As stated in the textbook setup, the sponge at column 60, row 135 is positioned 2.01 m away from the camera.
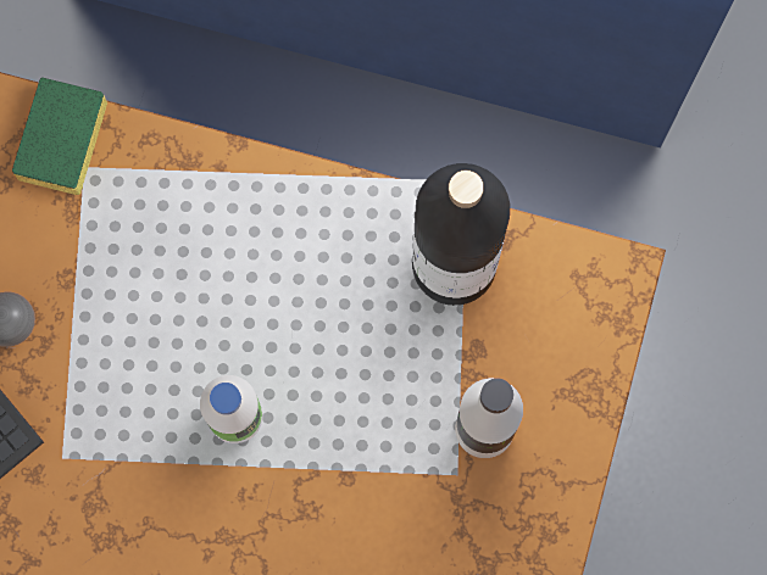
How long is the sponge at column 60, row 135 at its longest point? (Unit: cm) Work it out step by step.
Distance from the camera = 201.0 cm, as given
Endpoints: (44, 186), (74, 85)
Apparent size = sqrt((74 - 44)^2 + (186 - 85)^2) = 105 px
Focal length: about 1920 px
True size = distance from the camera * apparent size / focal length = 201.0 * 105 / 1920 = 11.0 cm
